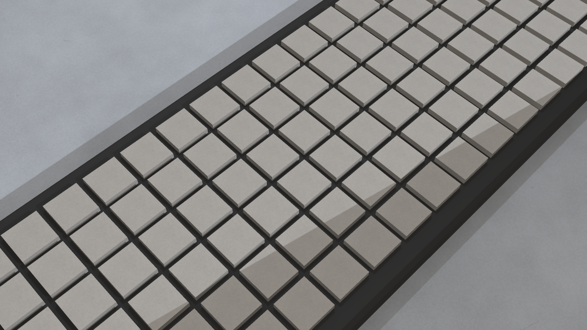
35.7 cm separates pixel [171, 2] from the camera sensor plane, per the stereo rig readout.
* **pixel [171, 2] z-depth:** 35.7 cm
